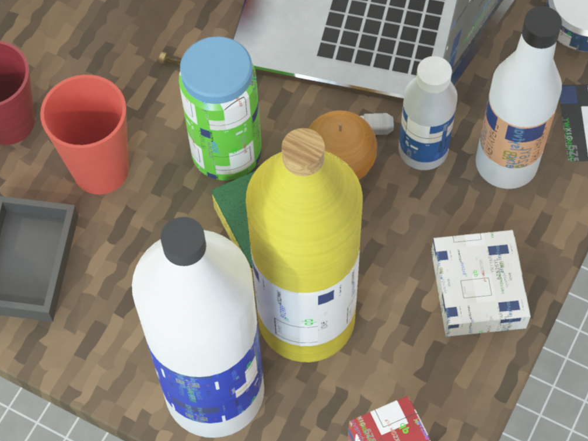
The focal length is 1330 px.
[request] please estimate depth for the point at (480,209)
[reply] Around 1255 mm.
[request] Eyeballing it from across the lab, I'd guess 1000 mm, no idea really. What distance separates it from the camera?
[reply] Around 1255 mm.
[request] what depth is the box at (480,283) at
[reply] Around 1189 mm.
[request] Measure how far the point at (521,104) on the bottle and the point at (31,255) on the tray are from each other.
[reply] Around 469 mm.
